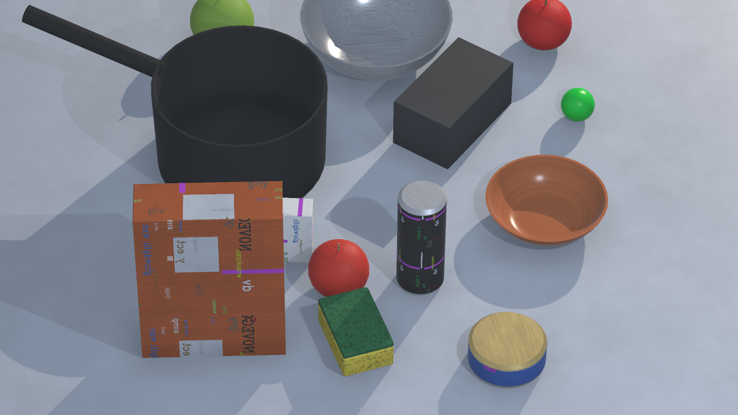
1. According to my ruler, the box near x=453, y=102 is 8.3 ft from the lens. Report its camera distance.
8.3 ft.
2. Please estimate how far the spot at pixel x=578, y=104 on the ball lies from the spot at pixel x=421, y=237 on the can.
0.8 ft.
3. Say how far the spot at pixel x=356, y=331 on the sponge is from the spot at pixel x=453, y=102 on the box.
0.8 ft.
